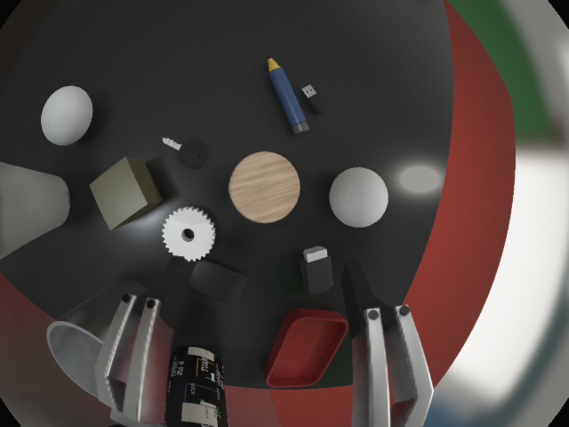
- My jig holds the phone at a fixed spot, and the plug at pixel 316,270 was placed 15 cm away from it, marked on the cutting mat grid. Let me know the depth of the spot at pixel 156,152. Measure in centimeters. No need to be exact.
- It's 12 cm away.
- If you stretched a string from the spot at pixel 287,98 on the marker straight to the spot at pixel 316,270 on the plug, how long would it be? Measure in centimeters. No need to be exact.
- 13 cm
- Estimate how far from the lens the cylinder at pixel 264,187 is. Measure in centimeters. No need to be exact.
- 11 cm.
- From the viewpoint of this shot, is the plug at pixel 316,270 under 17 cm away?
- yep
